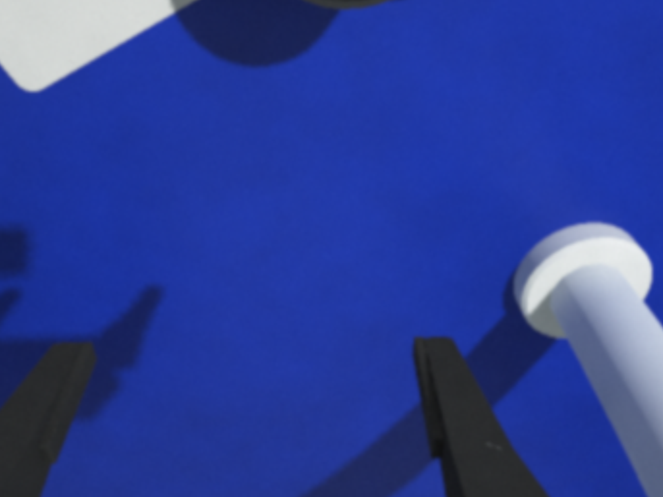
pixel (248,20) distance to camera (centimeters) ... 32.6
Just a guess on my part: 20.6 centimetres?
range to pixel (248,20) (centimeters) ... 32.6
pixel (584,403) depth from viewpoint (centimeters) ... 53.3
